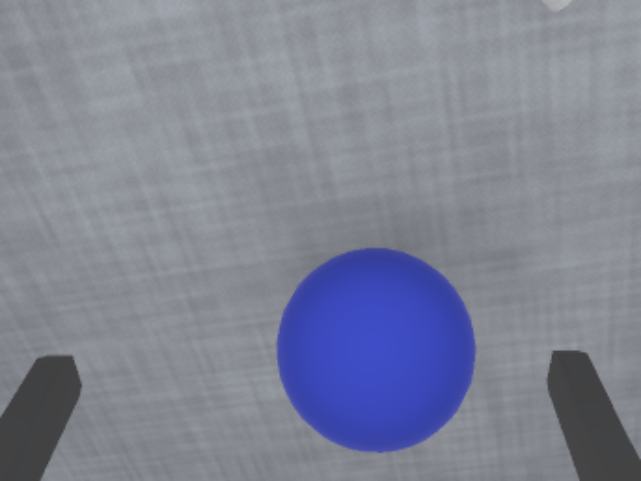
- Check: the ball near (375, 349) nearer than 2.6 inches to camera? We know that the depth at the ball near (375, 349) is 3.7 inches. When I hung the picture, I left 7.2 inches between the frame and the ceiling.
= No.
